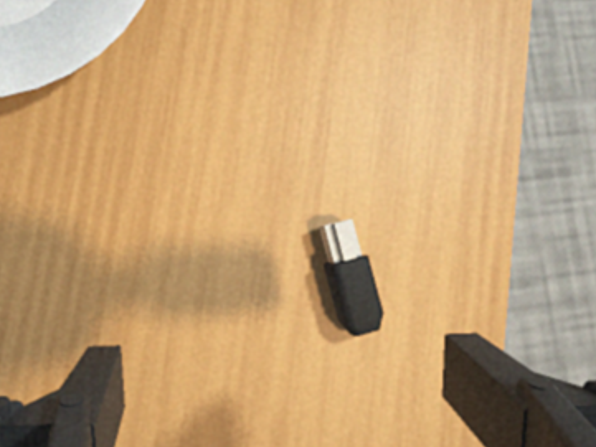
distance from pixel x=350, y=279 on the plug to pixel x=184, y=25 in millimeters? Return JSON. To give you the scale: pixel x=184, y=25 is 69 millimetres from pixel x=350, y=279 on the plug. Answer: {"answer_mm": 69}
